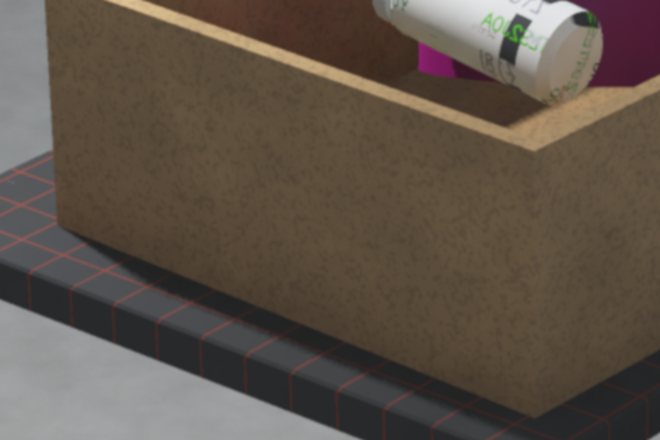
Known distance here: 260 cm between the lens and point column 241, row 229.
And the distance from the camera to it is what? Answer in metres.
2.6
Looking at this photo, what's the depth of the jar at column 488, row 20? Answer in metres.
2.58
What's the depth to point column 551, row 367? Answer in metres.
2.47
